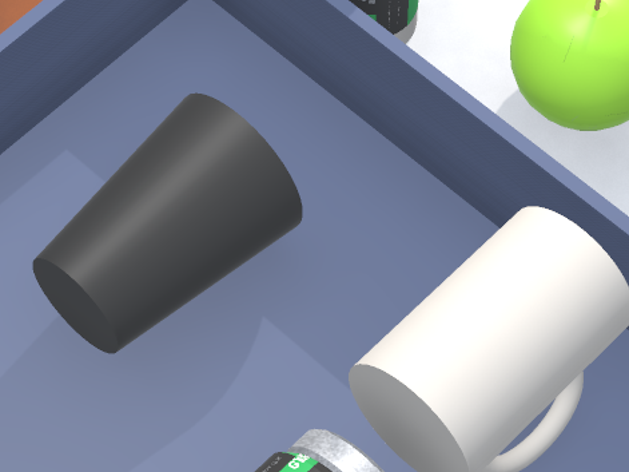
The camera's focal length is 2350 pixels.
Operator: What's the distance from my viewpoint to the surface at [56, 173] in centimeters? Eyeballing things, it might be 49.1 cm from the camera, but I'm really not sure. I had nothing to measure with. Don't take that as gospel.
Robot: Approx. 110.7 cm.
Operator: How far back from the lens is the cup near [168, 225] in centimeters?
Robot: Approx. 101.3 cm.
